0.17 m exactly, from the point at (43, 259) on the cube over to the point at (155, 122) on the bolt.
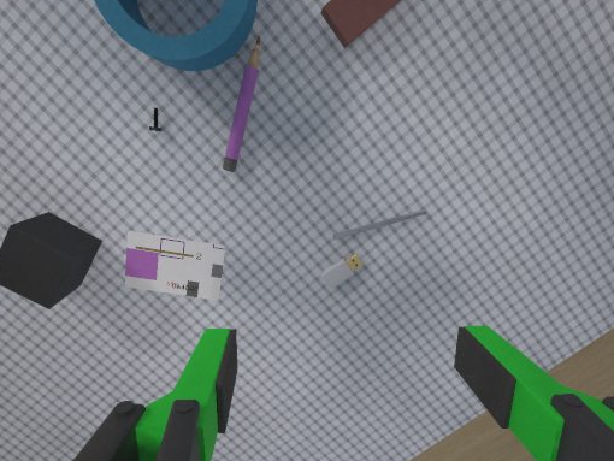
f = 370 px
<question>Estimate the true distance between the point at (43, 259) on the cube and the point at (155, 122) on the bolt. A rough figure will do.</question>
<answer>0.17 m</answer>
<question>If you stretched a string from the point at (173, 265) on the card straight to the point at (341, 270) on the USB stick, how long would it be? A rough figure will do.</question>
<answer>roughly 0.19 m</answer>
